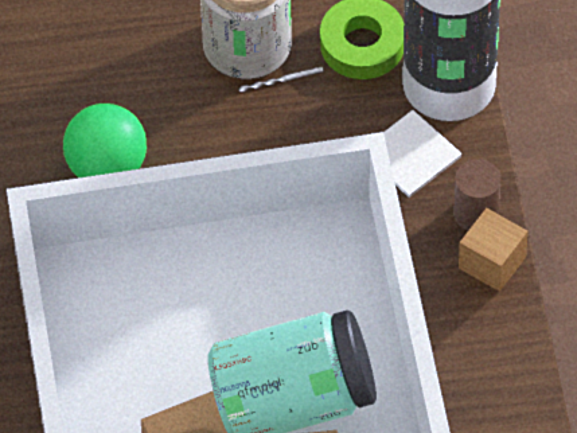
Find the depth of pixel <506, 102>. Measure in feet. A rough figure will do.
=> 14 feet
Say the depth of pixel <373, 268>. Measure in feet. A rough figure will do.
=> 11 feet
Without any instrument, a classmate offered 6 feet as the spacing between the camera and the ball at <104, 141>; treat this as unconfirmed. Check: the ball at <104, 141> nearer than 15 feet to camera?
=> Yes
